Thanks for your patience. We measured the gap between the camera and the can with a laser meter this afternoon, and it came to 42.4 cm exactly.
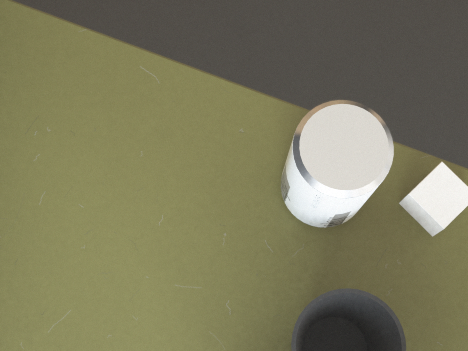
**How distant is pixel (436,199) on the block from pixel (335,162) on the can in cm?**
9.2 cm.

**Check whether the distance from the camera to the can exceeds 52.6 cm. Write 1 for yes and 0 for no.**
0

